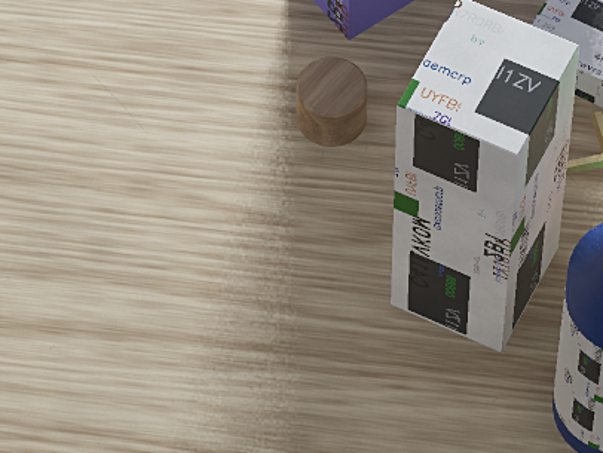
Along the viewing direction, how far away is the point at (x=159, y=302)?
Approx. 1.97 meters

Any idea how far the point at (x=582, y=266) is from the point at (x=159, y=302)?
Approx. 0.27 meters

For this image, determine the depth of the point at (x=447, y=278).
Approx. 1.91 meters

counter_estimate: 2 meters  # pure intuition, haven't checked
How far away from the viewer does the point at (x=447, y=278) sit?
Approx. 1.91 meters

